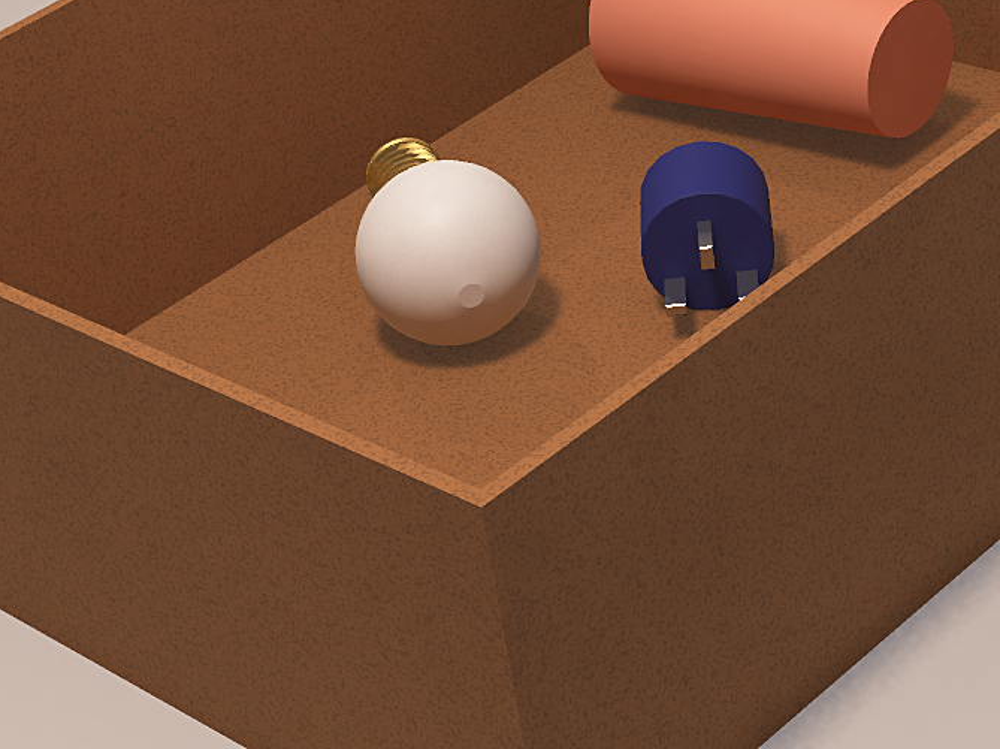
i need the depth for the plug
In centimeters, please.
85.6 cm.

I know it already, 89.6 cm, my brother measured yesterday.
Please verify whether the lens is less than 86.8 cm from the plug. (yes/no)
No.

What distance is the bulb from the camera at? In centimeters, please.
89 cm.

